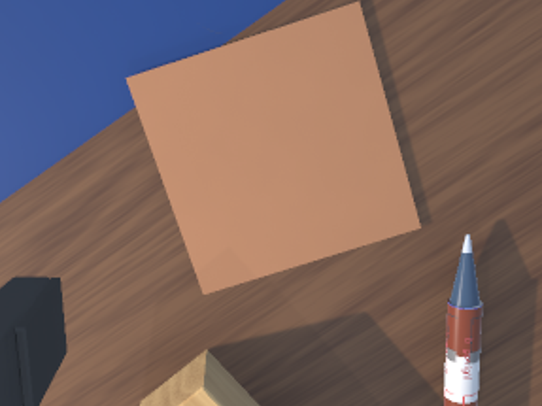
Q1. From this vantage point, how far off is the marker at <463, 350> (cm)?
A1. 34 centimeters

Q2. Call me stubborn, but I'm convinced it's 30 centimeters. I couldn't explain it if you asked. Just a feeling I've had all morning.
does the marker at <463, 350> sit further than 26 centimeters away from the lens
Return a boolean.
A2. true

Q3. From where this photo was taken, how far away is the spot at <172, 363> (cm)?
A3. 35 centimeters

